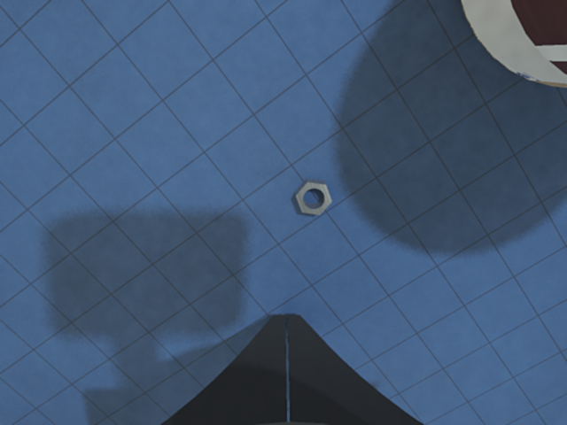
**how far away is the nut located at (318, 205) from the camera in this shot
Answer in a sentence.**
Along the camera's viewing axis, the nut located at (318, 205) is 5.3 inches out.

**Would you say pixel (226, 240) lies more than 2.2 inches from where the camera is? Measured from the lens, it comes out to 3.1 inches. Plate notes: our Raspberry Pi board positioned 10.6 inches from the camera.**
Yes.

